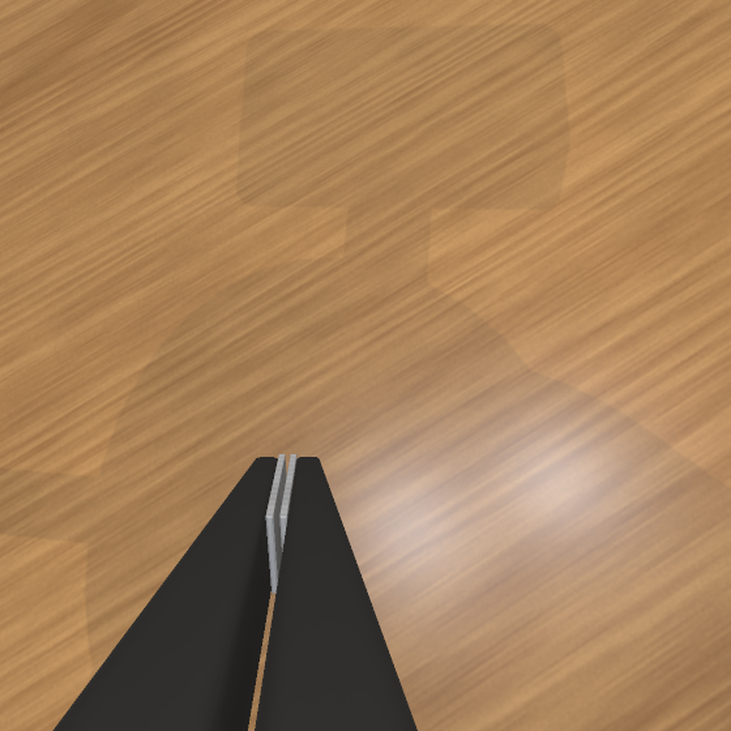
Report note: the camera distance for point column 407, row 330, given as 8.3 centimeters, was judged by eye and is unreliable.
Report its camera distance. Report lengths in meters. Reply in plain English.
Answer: In camera coordinates, point column 407, row 330 has a depth of 0.102m.
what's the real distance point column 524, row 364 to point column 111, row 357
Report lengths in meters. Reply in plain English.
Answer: Measured point to point, point column 524, row 364 and point column 111, row 357 are 0.087m apart.
